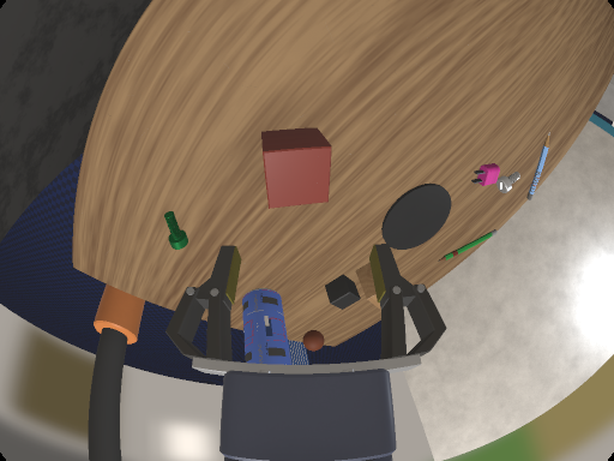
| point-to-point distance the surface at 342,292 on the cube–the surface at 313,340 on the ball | 14.9 cm. |
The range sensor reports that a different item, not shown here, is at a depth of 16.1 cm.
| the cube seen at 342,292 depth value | 29.2 cm. |
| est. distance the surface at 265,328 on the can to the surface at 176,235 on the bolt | 13.9 cm. |
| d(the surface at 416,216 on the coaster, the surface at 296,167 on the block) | 17.7 cm. |
